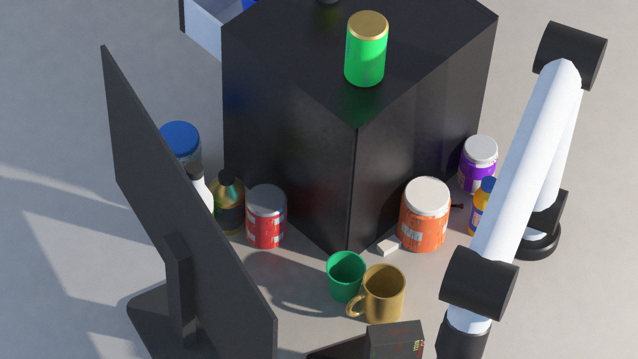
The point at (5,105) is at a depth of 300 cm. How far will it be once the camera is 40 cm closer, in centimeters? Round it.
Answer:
260 cm.
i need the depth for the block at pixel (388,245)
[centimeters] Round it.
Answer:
About 281 cm.
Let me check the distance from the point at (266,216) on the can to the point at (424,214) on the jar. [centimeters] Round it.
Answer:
About 28 cm.
